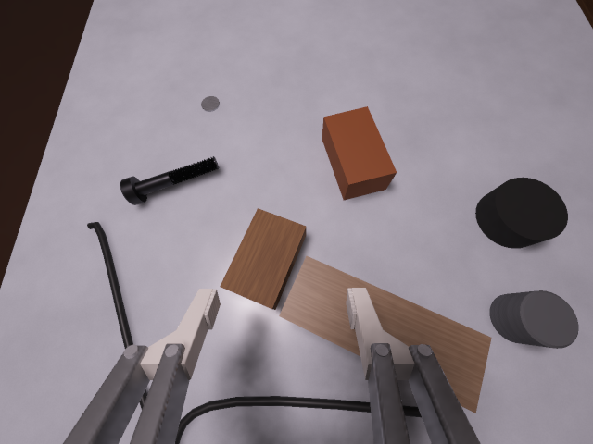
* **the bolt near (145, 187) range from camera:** 21.7 centimeters
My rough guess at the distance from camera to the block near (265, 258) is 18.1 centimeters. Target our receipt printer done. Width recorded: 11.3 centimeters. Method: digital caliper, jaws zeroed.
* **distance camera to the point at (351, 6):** 30.4 centimeters
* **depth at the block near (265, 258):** 18.7 centimeters
